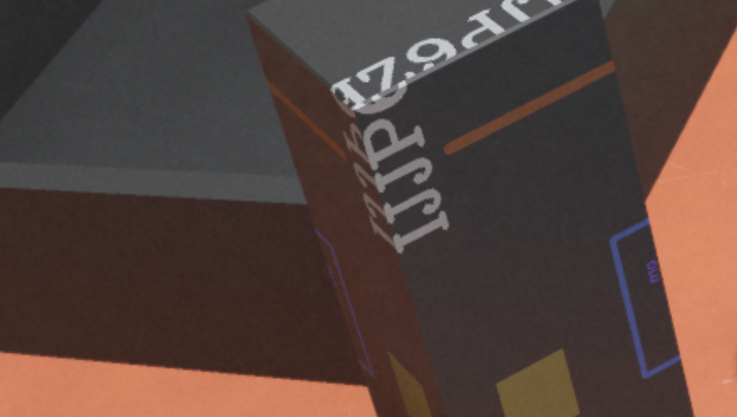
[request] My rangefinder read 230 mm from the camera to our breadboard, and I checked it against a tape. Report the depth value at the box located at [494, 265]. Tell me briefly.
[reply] Approximately 623 mm.
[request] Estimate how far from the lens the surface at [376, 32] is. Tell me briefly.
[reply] 609 mm or so.
